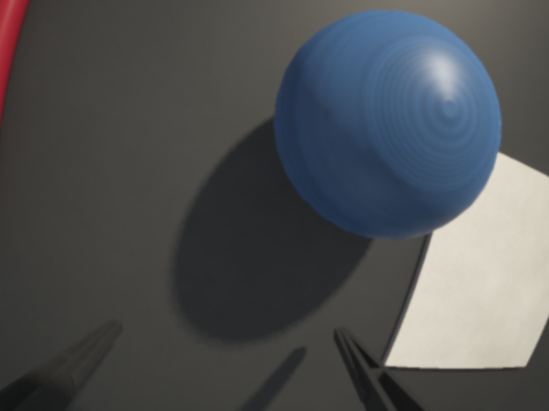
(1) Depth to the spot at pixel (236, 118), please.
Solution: approximately 102 mm
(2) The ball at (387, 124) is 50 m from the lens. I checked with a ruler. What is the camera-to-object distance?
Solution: About 50 mm, going by the photo. Is 50 m a typo?
